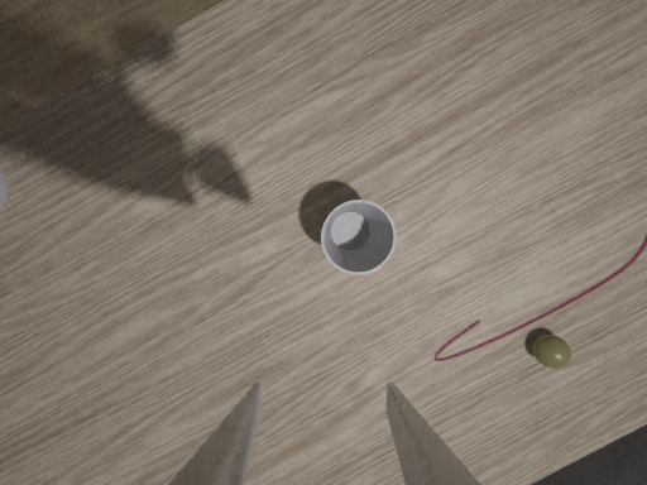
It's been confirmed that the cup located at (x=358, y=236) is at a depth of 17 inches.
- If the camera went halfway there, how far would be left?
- It works out to 8.5 inches.
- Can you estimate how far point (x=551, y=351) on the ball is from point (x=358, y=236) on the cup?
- The vector from point (x=358, y=236) on the cup to point (x=551, y=351) on the ball has a length of 11 inches.
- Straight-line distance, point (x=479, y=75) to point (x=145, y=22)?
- Measured point to point, point (x=479, y=75) and point (x=145, y=22) are 38.8 inches apart.
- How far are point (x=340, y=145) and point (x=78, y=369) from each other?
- The distance from point (x=340, y=145) to point (x=78, y=369) is 17.6 inches.
